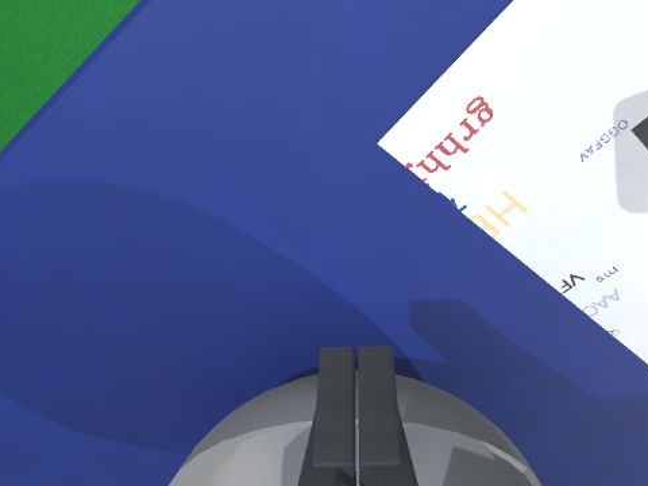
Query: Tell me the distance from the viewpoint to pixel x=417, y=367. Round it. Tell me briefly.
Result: Somewhere near 21 cm.
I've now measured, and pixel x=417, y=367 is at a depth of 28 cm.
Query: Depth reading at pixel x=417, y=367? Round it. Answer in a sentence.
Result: No need to estimate: it's 28 cm.
